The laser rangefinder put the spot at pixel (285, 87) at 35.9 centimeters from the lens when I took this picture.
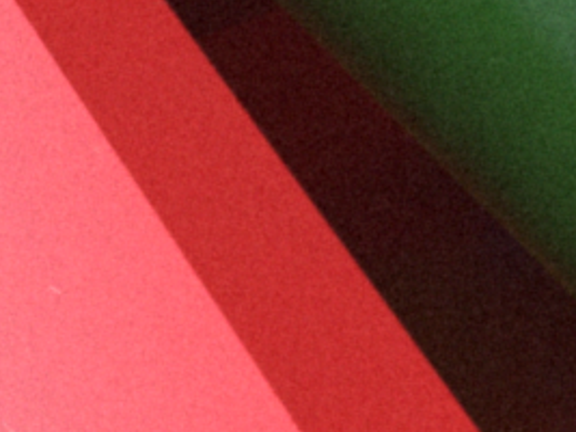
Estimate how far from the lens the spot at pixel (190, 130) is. 17.1 centimeters
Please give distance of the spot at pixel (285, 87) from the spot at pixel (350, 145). 1.5 centimeters
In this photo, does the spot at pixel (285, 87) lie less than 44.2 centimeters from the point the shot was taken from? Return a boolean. true
